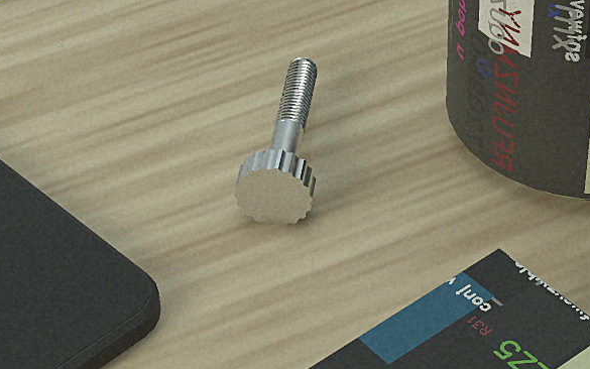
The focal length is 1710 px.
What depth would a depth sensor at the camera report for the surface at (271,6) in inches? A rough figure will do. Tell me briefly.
19 in.
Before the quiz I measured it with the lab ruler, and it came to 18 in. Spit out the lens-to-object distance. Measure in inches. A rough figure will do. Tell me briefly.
It's 18 in away.
